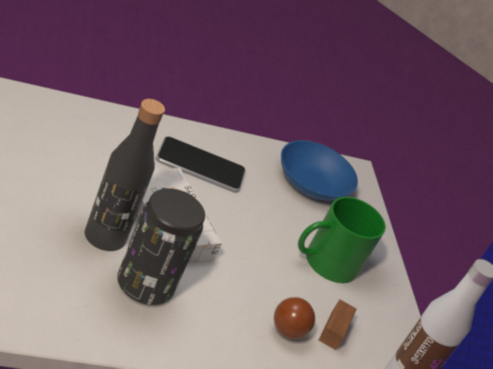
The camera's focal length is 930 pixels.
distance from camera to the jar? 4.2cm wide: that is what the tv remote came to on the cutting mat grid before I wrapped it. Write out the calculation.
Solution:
True size: about 7.8 cm
Endpoints: (133, 235), (190, 258)
Size in pixels = sqrt((190 - 133)^2 + (258 - 235)^2) = 61 px
Distance = focal length * true size / size in pixels = 930 * 7.8 / 61 = 118.9 cm
